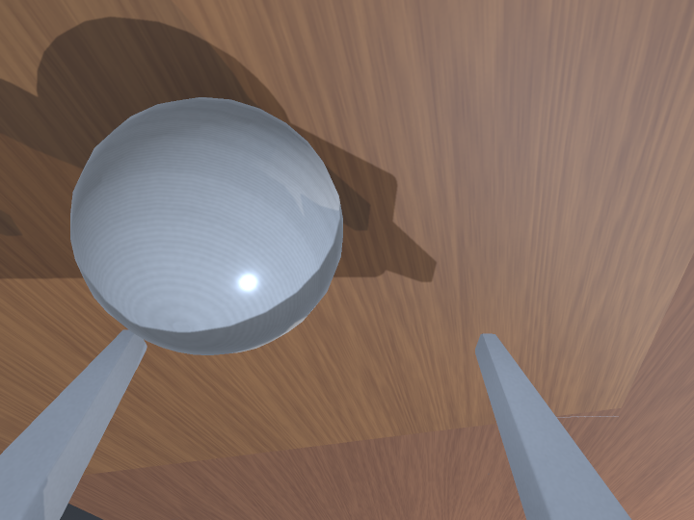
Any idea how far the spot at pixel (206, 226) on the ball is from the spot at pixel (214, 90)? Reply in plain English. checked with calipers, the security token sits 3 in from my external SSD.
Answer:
I get 1.7 in.
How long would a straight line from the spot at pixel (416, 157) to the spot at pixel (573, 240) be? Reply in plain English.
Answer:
About 2.2 in, straight-line.
